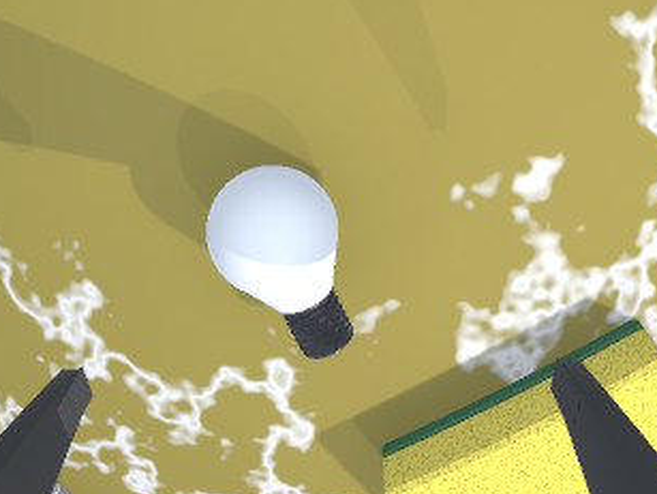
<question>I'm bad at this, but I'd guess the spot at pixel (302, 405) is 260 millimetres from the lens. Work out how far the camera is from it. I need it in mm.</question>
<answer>195 millimetres</answer>
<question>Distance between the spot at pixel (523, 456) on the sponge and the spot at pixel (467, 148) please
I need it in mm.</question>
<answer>102 millimetres</answer>
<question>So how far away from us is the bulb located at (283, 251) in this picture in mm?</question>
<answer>132 millimetres</answer>
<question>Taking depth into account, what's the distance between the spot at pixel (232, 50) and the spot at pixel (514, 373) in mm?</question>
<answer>141 millimetres</answer>
